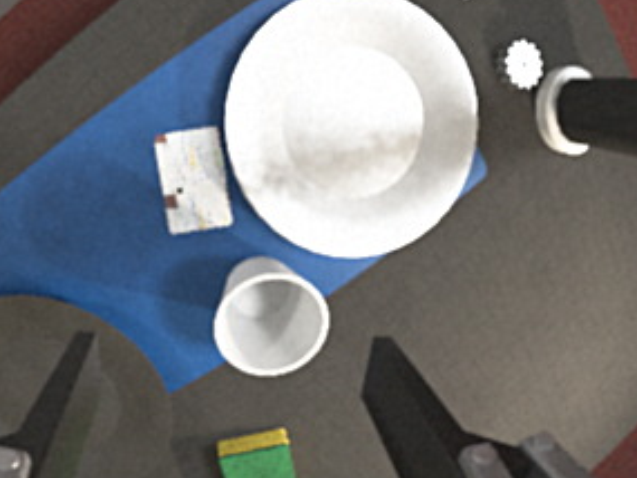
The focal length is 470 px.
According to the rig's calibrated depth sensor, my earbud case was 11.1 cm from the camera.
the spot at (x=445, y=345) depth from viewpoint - 50.5 cm.
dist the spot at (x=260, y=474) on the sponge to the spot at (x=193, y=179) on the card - 31.6 cm.
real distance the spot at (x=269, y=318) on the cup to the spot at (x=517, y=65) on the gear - 33.6 cm.
